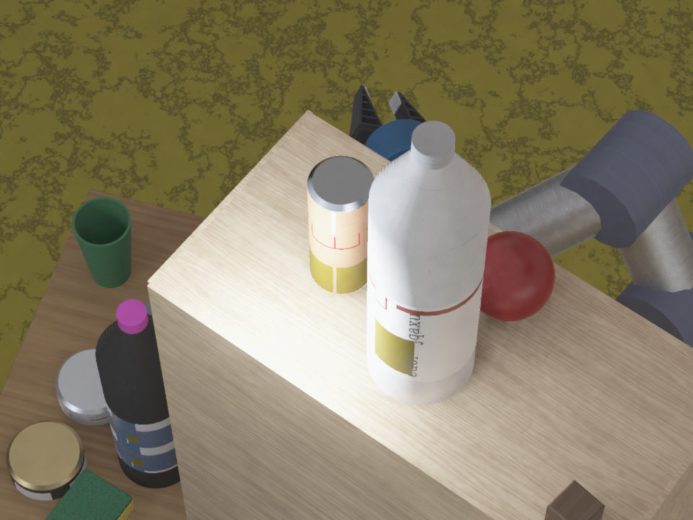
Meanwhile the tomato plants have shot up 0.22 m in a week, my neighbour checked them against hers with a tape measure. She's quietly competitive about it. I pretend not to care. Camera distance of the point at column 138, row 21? Approximately 3.72 m.
